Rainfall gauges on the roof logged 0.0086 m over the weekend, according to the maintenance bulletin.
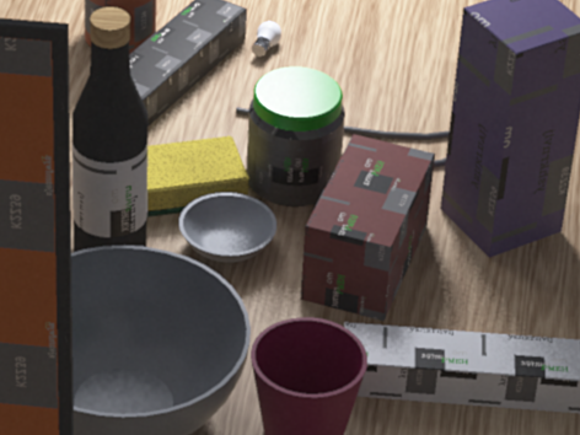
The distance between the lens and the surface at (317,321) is 1.69 m.
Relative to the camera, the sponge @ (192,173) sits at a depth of 1.9 m.
